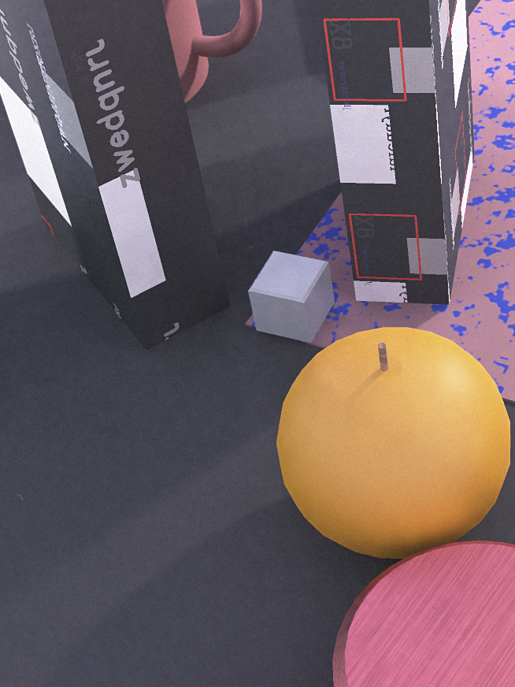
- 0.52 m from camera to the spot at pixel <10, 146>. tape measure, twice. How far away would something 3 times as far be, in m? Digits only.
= 1.56
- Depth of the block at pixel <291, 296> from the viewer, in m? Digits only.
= 0.412
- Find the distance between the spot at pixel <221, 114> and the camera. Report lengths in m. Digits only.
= 0.515
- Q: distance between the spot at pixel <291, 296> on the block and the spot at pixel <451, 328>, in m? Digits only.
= 0.05
